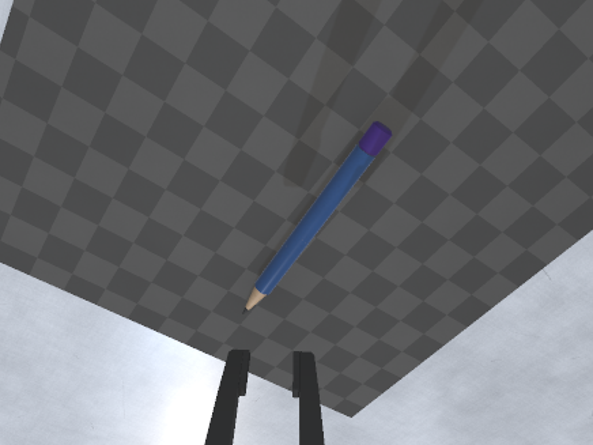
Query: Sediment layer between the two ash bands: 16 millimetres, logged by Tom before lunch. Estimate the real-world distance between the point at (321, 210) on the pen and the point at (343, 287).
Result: 50 millimetres
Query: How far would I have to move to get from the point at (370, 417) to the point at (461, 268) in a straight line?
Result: 121 millimetres
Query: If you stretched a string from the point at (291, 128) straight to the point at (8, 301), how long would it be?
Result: 166 millimetres
